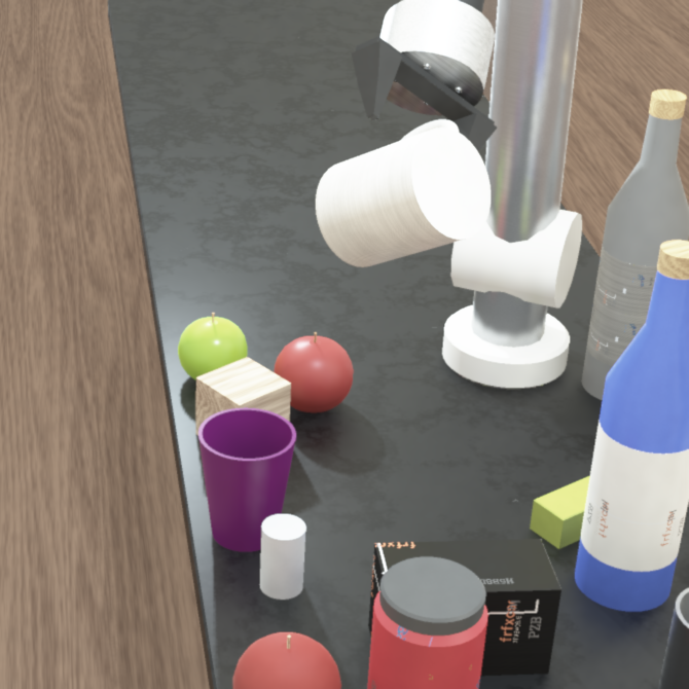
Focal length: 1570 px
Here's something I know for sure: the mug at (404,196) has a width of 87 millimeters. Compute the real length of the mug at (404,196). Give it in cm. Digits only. 14
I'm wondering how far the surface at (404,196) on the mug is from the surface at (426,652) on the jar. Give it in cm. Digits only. 35.4
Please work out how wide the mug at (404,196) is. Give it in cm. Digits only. 8.7
